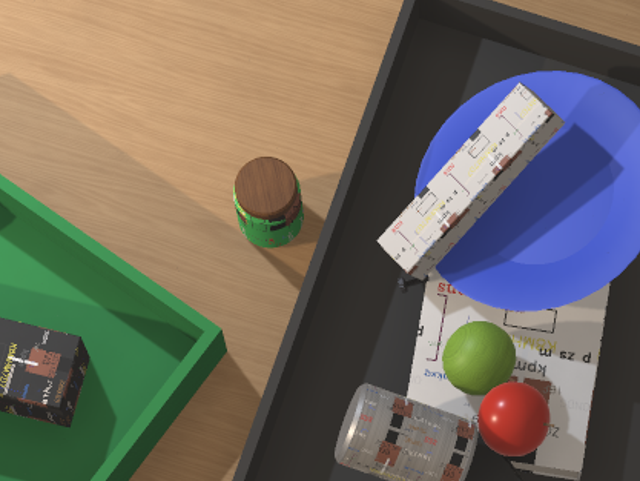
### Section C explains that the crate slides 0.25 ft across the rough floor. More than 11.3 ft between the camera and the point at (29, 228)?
No

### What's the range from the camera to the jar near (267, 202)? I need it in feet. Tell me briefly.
The camera is 7.8 ft from the jar near (267, 202).

